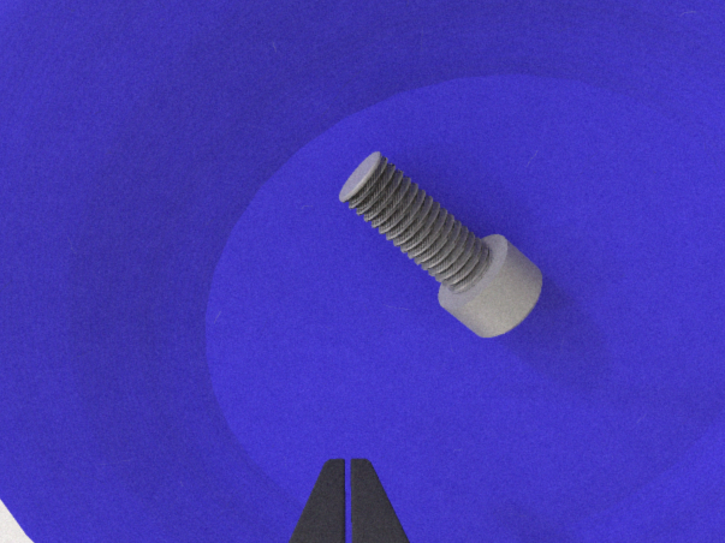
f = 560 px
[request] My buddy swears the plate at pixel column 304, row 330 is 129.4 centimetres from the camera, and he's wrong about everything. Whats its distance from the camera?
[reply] around 13 centimetres
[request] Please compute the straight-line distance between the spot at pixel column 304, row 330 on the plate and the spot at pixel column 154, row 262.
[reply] around 3.6 centimetres
